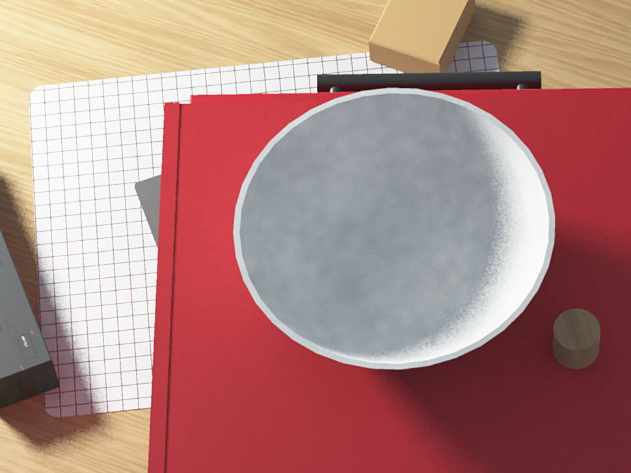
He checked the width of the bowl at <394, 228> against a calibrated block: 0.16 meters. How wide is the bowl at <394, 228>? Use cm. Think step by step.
Real size = 16.0 cm, as given
There's nothing to calculate: the width is 16.0 cm.
